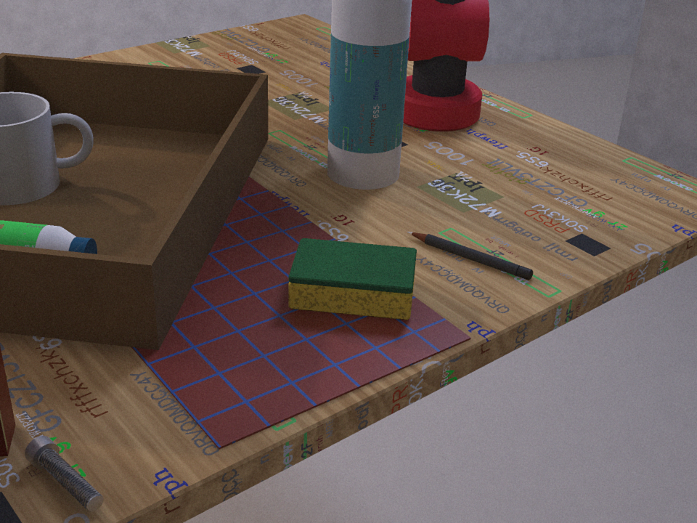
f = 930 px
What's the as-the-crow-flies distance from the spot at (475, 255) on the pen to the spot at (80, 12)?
262.5 centimeters
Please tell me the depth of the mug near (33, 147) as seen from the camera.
86.8 centimeters
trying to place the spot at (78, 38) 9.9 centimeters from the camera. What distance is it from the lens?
314.8 centimeters
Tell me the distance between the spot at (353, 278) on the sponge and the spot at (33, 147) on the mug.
34.6 centimeters
